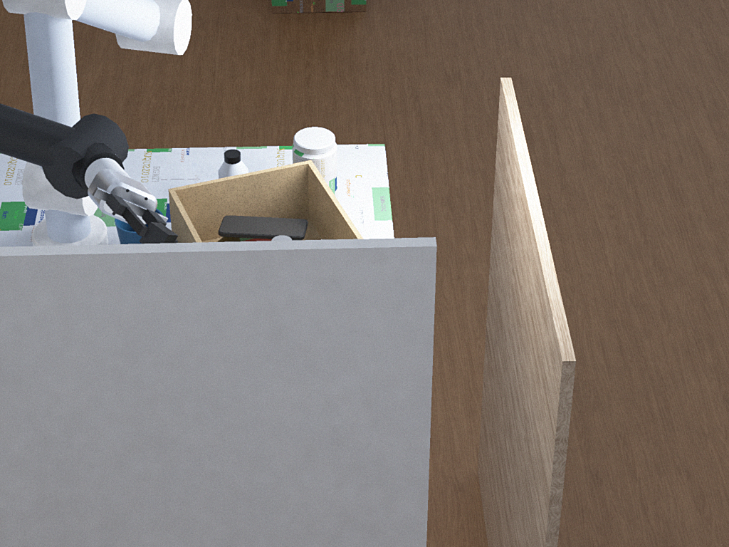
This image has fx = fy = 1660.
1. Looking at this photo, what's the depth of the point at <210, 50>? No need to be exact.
532 centimetres.
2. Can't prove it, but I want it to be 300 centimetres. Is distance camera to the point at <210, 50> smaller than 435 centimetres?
No.
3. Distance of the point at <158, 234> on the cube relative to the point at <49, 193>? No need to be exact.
55 centimetres.
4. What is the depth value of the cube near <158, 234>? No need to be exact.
231 centimetres.
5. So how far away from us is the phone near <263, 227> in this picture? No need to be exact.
285 centimetres.
